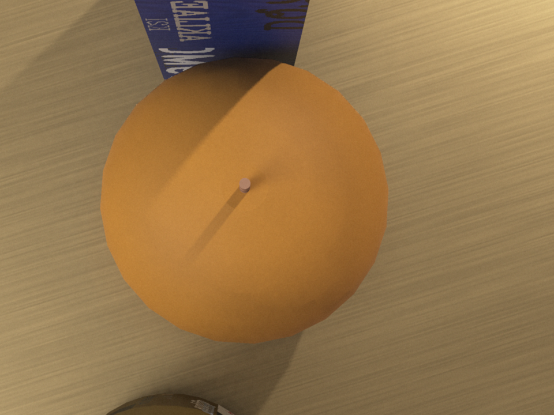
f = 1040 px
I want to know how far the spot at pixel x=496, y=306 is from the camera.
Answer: 313 millimeters
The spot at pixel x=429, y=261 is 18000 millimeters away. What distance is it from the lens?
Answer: I think there's been a mix-up: it looks like 313 millimeters, not 18000 millimeters.
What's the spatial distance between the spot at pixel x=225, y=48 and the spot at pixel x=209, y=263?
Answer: 62 millimeters
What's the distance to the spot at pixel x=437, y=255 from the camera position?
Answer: 314 millimeters
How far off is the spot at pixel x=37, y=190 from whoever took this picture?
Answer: 311 millimeters
